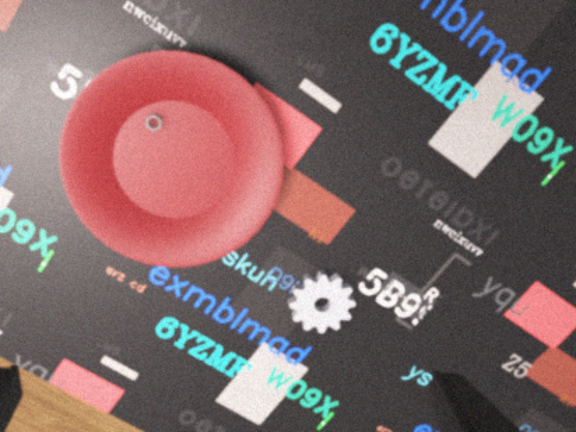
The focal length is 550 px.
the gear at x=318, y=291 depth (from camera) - 0.403 meters
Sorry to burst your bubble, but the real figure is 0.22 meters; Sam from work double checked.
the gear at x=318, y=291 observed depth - 0.22 meters
